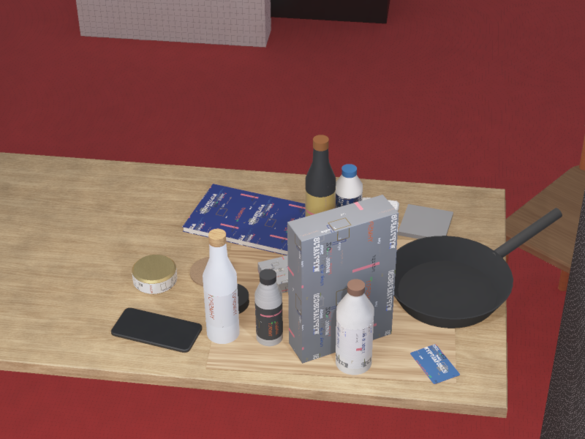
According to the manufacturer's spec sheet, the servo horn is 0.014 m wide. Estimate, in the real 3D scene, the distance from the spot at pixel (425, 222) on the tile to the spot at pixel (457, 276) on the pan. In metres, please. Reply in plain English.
Around 0.17 m, point to point.
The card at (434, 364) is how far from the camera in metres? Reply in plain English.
Its depth is about 2.08 m.
